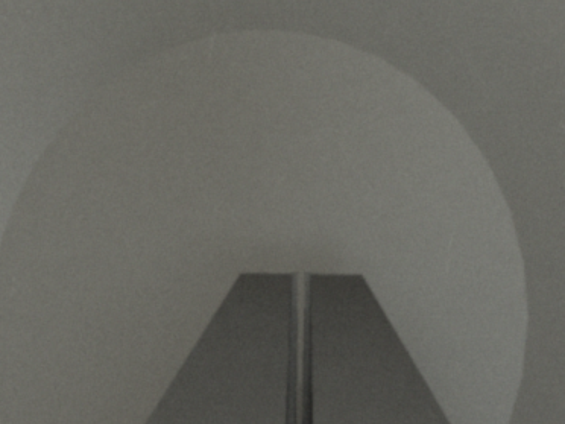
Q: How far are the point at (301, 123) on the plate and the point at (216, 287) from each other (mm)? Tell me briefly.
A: approx 30 millimetres
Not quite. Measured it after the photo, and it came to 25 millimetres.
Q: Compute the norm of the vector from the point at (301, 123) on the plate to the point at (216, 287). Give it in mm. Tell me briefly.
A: I'll go with the given 25 millimetres.
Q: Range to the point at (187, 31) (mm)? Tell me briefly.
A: The depth is 113 millimetres.
